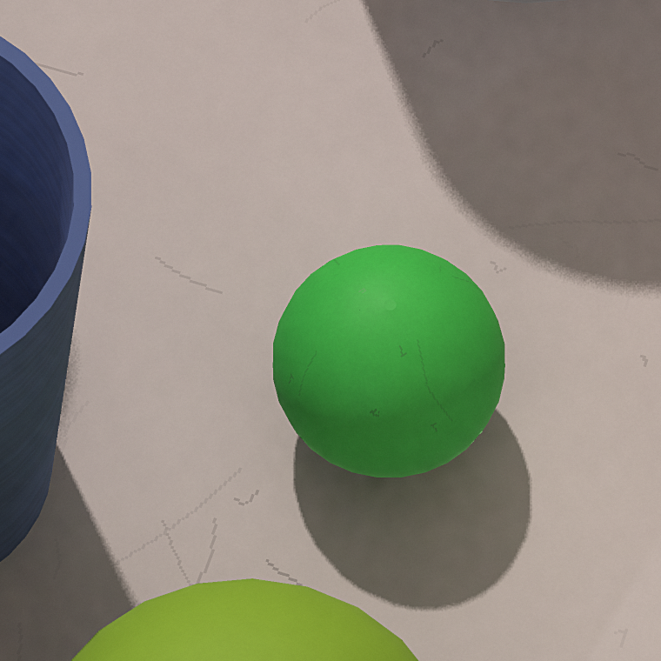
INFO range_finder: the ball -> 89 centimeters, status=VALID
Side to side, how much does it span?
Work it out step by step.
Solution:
Distance ≈ 89.0 cm (your figure)
Opposite edges: (273, 361), (504, 361)
Size in the image = 504 − 273 = 231 px
Focal length ≈ 4710 px
Actual size = distance × size in the image / focal length = 89.0 × 231 / 4710 = 4.4 cm
